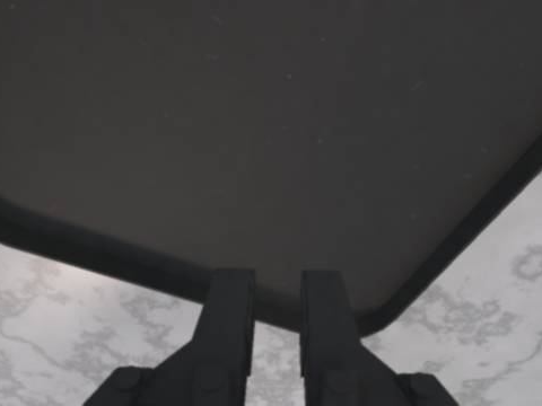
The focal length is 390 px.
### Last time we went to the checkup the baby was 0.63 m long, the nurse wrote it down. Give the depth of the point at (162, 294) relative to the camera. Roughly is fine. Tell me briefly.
Roughly 0.27 m from the viewpoint.

